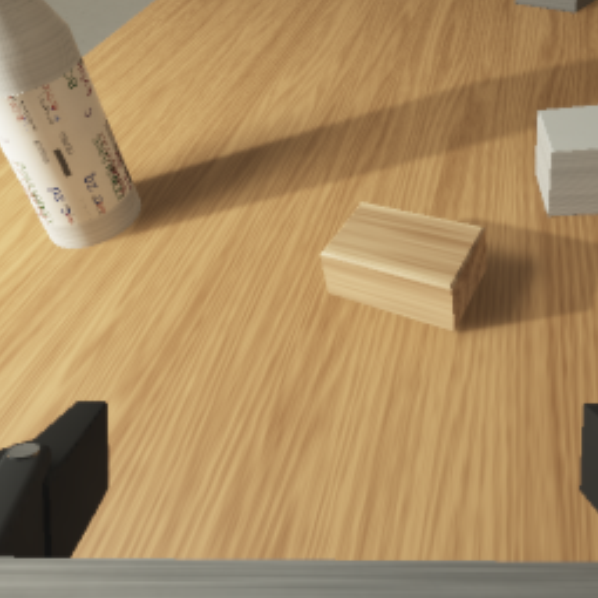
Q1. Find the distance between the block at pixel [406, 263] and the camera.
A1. 22.3 centimeters

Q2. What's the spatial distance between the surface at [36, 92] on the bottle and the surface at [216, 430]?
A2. 15.6 centimeters

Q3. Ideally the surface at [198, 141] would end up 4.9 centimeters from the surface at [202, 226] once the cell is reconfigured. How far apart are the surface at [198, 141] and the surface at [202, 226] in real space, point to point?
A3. 8.6 centimeters

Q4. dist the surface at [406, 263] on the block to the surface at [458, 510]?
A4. 8 centimeters

